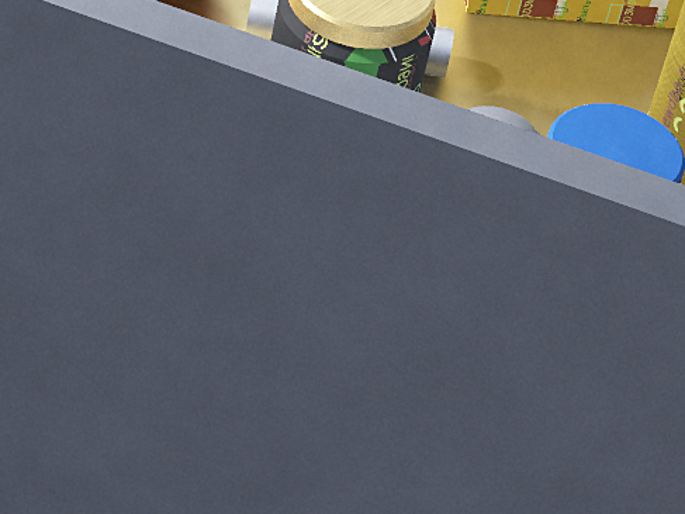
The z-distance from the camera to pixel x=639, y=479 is 1114 millimeters.
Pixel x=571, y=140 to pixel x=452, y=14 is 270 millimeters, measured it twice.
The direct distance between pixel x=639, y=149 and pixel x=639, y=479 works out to 360 millimeters.
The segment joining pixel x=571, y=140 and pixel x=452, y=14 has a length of 270 millimeters.
